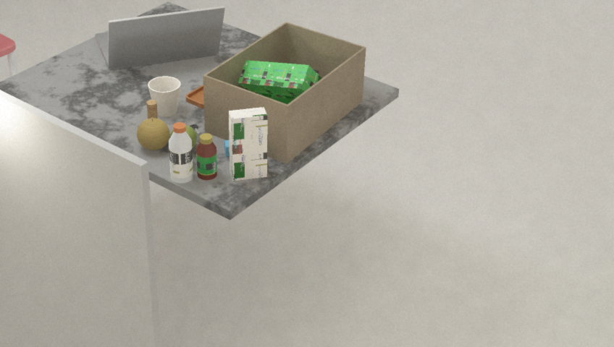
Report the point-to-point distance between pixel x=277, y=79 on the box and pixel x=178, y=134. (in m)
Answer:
0.36 m.
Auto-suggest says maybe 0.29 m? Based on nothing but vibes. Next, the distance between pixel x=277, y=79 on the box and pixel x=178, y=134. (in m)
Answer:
0.36 m.
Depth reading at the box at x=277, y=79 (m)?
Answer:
2.64 m.
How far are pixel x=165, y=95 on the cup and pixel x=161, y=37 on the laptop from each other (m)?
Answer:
0.27 m.
